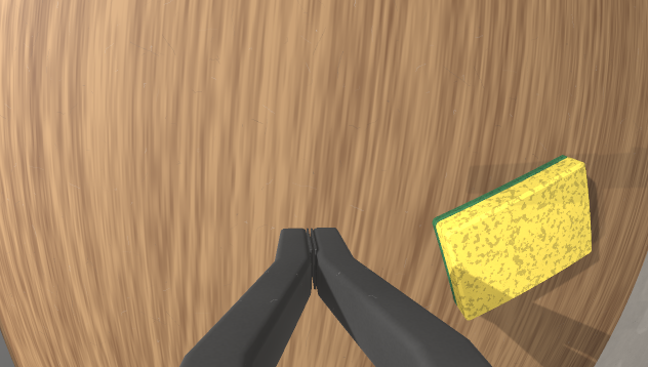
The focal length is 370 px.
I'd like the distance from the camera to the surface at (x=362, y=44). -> 0.192 metres.
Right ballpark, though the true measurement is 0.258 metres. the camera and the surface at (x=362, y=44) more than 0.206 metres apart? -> Yes.
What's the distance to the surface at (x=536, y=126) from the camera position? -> 0.287 metres.
